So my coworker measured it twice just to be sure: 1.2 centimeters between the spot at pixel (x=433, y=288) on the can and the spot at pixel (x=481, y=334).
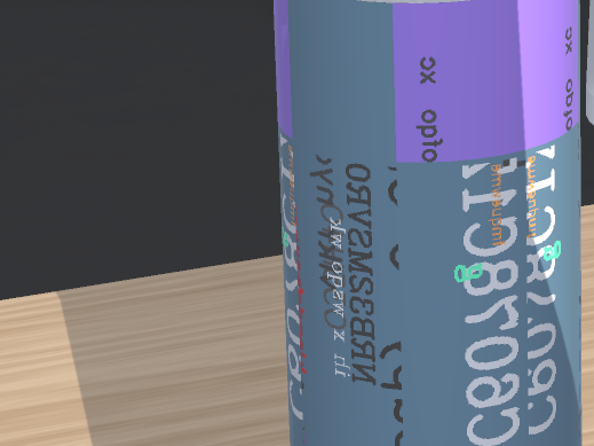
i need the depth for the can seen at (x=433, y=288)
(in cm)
~55.3 centimeters
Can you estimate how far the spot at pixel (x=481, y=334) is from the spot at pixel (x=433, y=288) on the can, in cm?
1.2 centimeters
